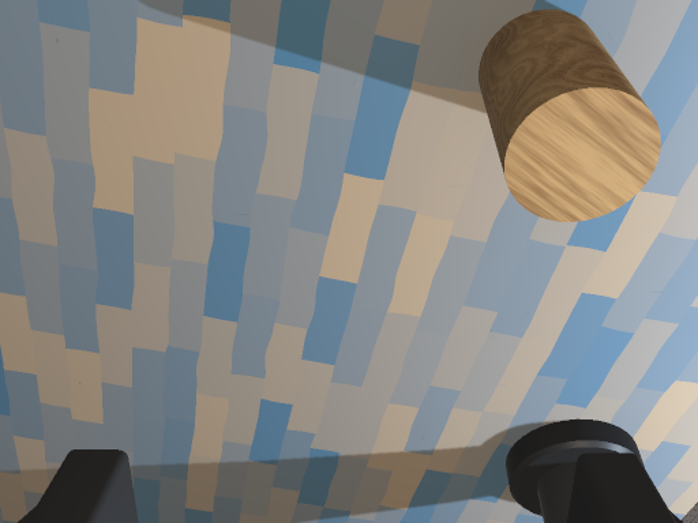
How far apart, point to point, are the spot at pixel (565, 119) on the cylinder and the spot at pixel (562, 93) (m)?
0.009 meters
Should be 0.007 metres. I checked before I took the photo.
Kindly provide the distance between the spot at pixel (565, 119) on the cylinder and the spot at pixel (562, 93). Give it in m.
0.007 meters
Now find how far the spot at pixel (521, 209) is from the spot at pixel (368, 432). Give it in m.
0.149 meters
